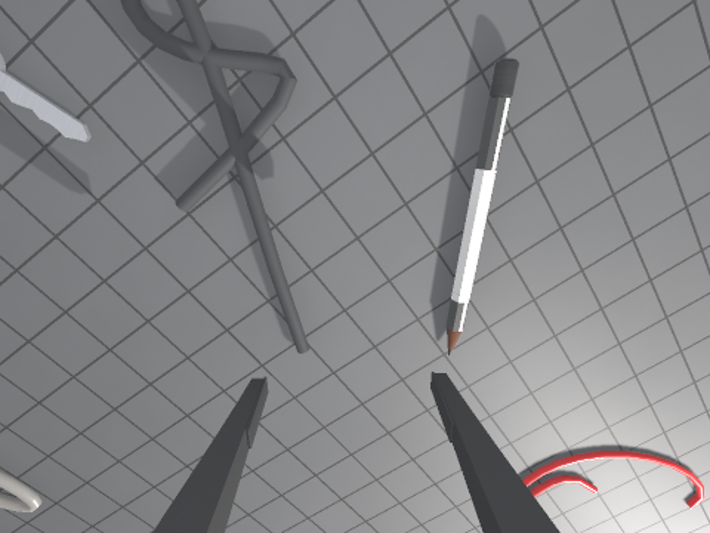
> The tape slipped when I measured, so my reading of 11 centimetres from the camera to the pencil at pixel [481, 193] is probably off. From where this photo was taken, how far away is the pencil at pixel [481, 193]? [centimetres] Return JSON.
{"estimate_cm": 14.5}
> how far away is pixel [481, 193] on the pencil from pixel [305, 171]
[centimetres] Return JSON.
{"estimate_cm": 7.2}
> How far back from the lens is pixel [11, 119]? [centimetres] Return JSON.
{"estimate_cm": 13.2}
